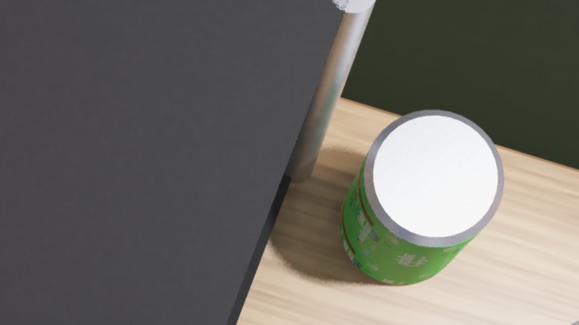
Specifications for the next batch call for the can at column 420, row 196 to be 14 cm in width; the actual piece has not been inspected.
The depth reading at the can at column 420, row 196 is 74 cm.
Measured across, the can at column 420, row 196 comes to 6 cm.
